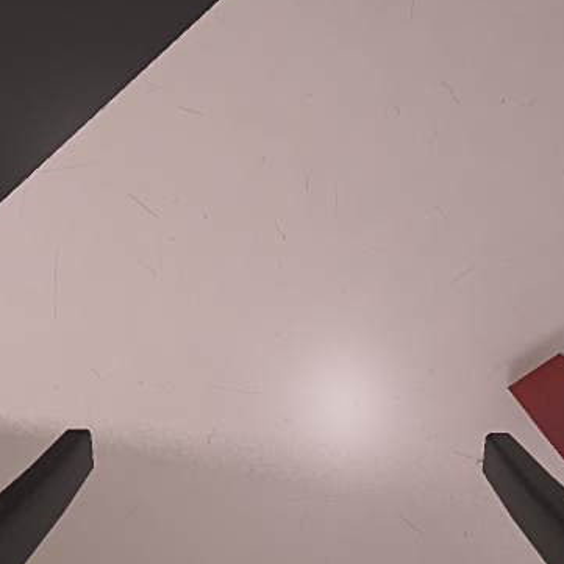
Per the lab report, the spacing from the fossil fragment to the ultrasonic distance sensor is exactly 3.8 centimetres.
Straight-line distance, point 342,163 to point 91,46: 108.9 centimetres.
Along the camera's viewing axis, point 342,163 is 44.2 centimetres out.
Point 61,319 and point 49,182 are 10.7 centimetres apart.
